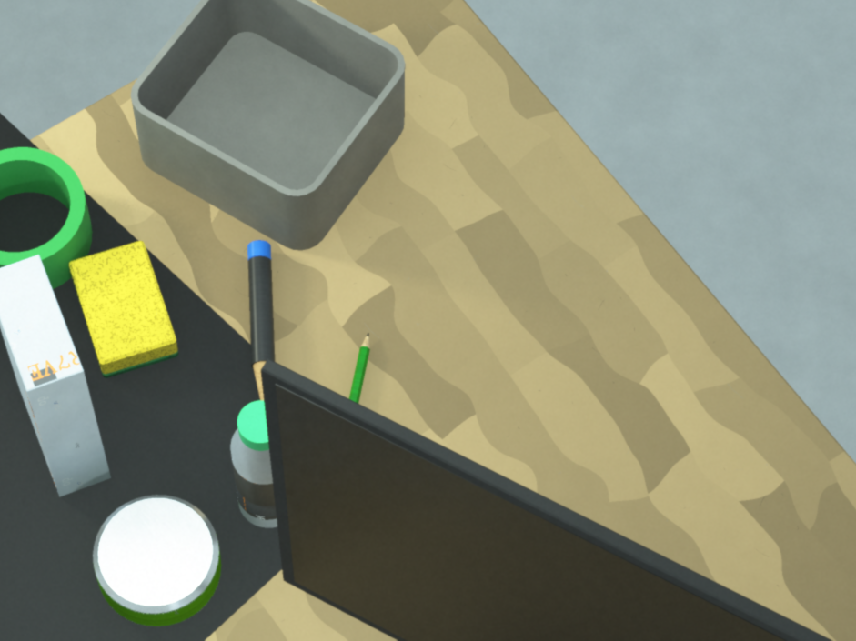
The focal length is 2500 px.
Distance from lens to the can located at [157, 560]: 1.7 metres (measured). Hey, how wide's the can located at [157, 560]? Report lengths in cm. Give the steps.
Depth ≈ 170.0 cm (as stated)
Edges: (96, 577), (217, 544)
Apparent size = √((217 − 96)² + (577 − 544)²) = 125 px
Real size = depth × apparent size / focal length = 170.0 × 125 / 2500 = 8.5 cm
